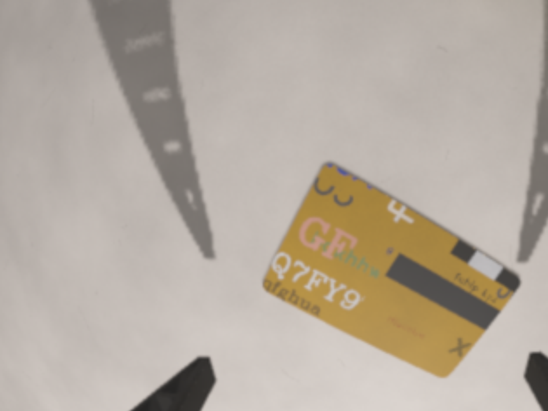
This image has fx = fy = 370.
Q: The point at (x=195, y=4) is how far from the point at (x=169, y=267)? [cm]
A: 10.2 centimetres
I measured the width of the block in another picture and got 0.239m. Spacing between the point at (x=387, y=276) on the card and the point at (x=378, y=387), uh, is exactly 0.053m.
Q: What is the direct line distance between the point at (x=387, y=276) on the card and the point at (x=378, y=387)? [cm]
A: 5.3 centimetres
